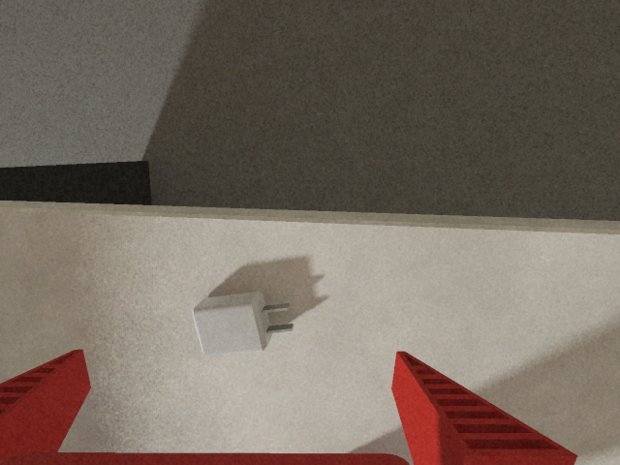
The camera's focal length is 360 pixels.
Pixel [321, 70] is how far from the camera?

about 78.8 cm

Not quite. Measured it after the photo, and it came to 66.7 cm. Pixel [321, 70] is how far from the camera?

66.7 cm

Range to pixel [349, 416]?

about 18.8 cm

